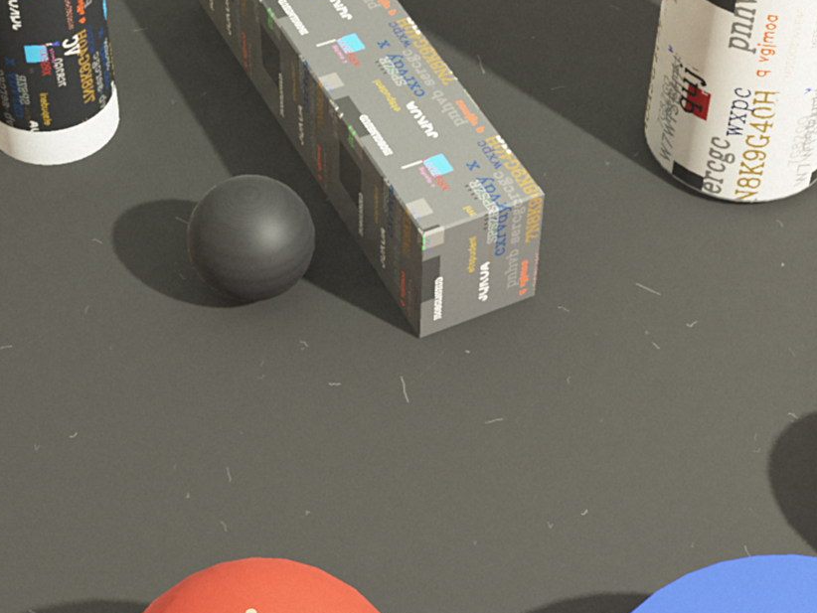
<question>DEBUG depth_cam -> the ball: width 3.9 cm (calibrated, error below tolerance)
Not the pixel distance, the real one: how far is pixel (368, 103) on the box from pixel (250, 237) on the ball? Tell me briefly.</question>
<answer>It comes to 6 cm.</answer>
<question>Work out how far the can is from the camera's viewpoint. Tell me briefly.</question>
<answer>That's 59.6 cm.</answer>
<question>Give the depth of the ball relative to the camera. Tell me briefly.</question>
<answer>59.1 cm.</answer>
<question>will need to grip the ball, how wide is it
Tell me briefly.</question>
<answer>3.9 cm wide.</answer>
